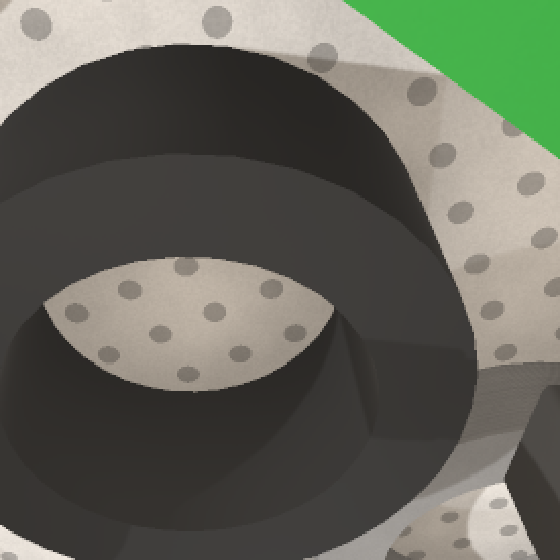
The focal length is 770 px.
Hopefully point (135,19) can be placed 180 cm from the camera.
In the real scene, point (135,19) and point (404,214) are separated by 6.6 cm, point to point.
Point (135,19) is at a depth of 15.6 cm.
